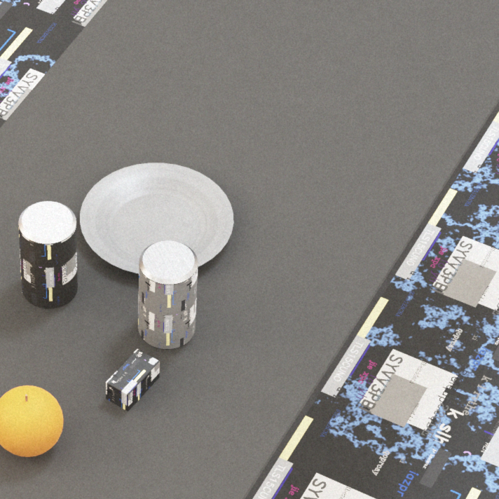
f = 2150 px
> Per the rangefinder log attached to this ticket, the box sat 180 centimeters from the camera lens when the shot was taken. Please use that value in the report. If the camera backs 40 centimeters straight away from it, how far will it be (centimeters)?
220 centimeters.
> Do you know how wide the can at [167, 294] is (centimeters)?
5 centimeters.
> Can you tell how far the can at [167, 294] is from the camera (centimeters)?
179 centimeters.
